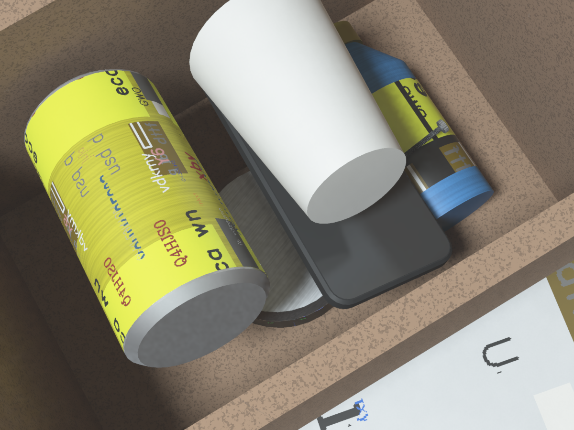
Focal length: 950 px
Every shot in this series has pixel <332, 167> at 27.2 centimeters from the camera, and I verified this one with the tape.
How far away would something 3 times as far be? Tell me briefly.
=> It works out to 81.6 centimeters.
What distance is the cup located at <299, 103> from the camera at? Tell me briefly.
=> It's 27.9 centimeters away.
